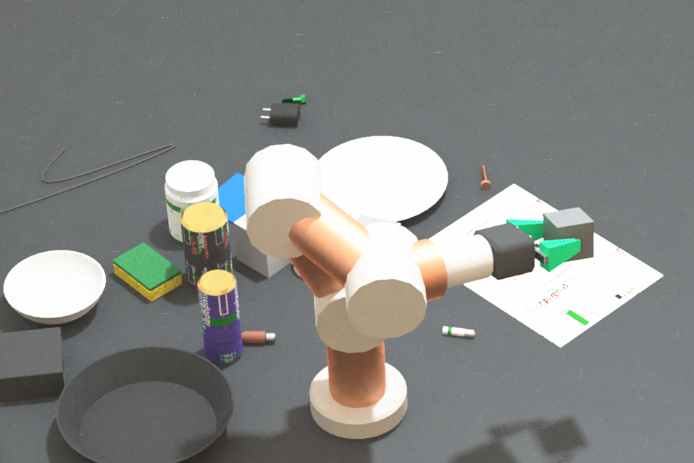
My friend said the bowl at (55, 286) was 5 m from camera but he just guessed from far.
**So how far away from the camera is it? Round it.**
4.2 m

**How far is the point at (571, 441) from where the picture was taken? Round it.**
4 m

